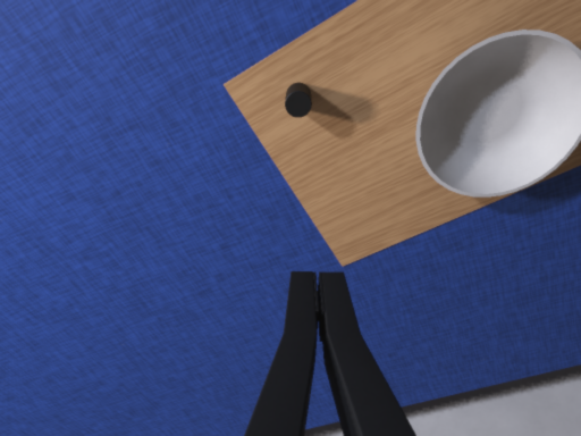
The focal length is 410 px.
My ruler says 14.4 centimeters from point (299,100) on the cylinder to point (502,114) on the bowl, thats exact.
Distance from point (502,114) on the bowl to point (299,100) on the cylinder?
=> 14.4 centimeters
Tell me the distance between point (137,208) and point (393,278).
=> 23.2 centimeters
